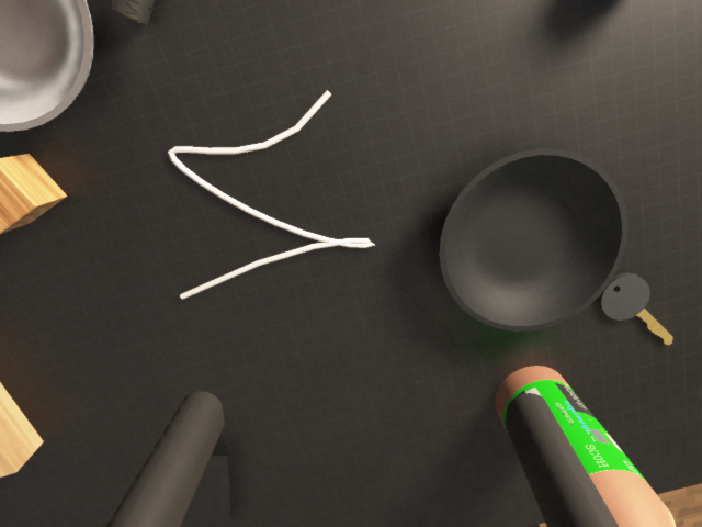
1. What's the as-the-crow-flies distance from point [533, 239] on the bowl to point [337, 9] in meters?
approx 0.149m
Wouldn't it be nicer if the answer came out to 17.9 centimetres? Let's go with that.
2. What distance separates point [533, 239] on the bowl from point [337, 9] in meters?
roughly 0.149m
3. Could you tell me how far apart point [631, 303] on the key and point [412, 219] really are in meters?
That's roughly 0.137m.
